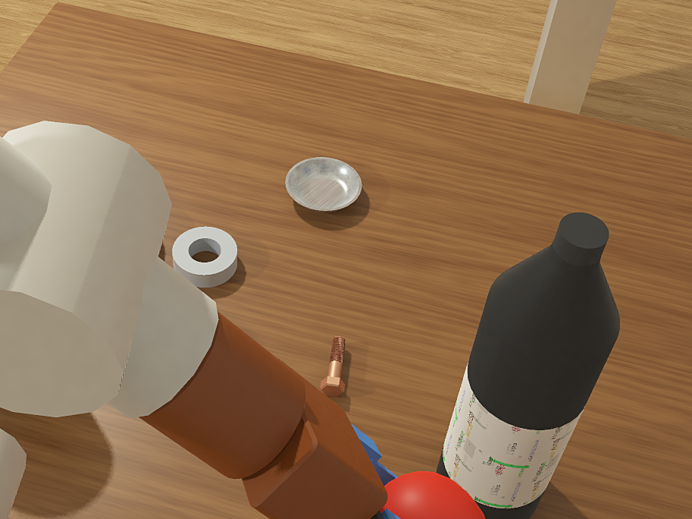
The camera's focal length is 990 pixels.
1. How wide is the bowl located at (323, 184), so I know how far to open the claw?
~7.9cm.
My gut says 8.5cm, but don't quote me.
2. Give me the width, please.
~7.9cm.
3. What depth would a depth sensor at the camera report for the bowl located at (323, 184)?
~105.4cm.
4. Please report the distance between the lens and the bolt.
~88.5cm.
